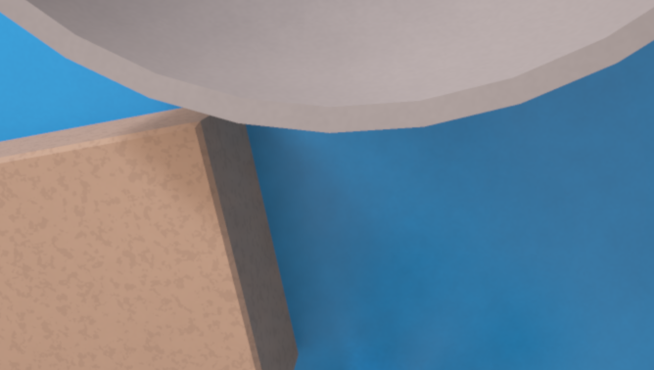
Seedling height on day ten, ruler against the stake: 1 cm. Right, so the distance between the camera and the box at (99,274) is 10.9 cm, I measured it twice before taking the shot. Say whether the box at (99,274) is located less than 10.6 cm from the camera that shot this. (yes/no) No.
